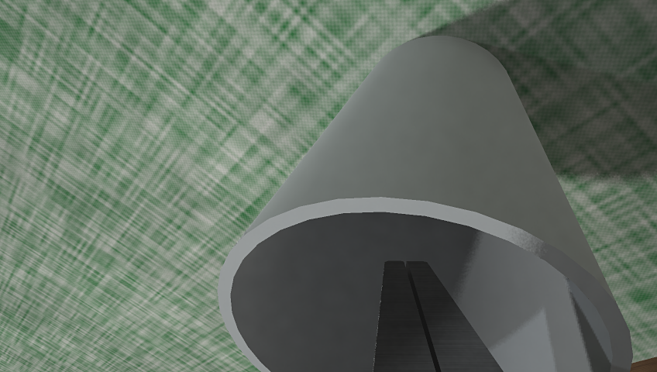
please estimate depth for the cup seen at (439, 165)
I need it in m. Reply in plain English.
Roughly 0.076 m.
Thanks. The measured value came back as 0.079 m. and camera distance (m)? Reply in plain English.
It's 0.079 m away.
